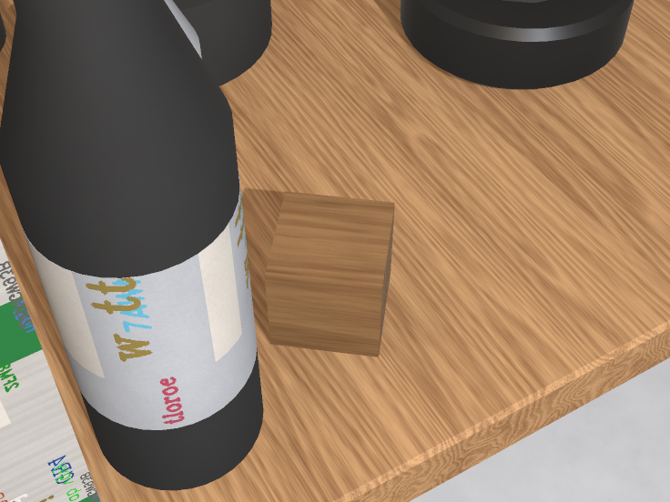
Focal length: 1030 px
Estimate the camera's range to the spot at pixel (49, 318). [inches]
The camera is separated from the spot at pixel (49, 318) by 15.5 in.

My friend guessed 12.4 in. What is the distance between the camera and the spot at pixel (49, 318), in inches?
The distance between the lens and the spot at pixel (49, 318) is 15.5 in.

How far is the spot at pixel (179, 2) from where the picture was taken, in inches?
The scene depth at the spot at pixel (179, 2) is 17.5 in.

